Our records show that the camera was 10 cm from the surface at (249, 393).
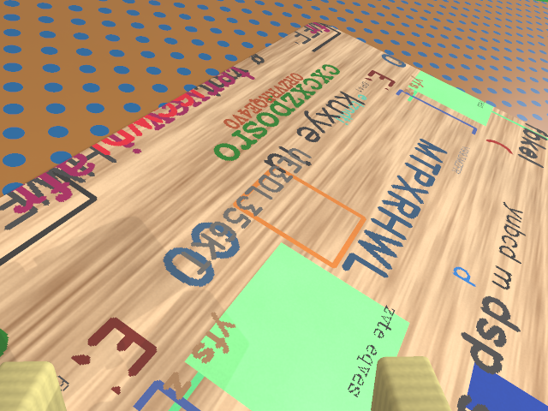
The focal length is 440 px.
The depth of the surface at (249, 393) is 10 cm.
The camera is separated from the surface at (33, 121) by 14.3 cm.
